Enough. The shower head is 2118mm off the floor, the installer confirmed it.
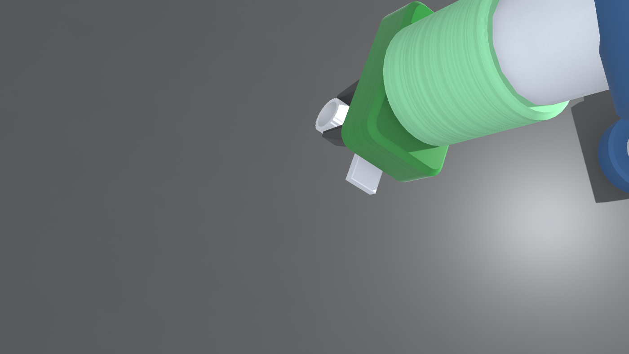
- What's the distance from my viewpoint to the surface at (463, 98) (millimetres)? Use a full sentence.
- The distance from the camera to the surface at (463, 98) is 297mm.
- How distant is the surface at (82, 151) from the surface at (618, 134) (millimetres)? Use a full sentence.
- In the real scene, the surface at (618, 134) and the surface at (82, 151) are separated by 611mm, point to point.
